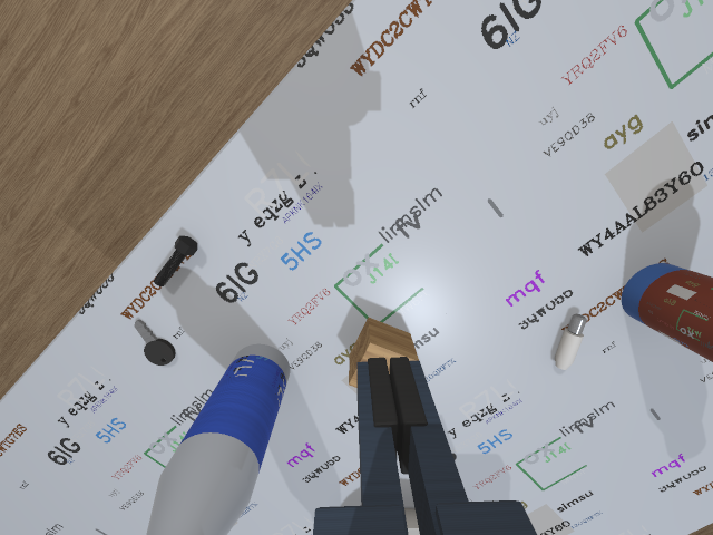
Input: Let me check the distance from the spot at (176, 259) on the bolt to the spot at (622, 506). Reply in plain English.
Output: Straight-line distance, the spot at (176, 259) on the bolt to the spot at (622, 506): 18 inches.
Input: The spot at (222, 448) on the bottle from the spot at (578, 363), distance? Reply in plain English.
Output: The 3D distance between the spot at (222, 448) on the bottle and the spot at (578, 363) comes to 10 inches.
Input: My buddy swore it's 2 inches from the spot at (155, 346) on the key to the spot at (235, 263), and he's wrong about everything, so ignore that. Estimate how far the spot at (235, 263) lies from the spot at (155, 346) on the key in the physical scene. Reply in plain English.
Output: Measured point to point, the spot at (155, 346) on the key and the spot at (235, 263) are 4 inches apart.
